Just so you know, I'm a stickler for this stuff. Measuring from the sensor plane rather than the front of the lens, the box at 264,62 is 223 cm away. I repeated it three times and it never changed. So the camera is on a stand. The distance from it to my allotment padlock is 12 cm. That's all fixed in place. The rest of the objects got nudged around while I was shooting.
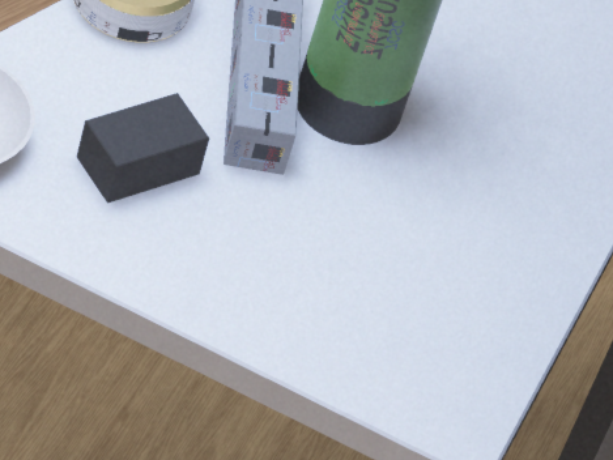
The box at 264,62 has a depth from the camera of 223 cm.
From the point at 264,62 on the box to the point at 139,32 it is 9 cm.
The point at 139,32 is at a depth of 226 cm.
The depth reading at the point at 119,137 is 216 cm.
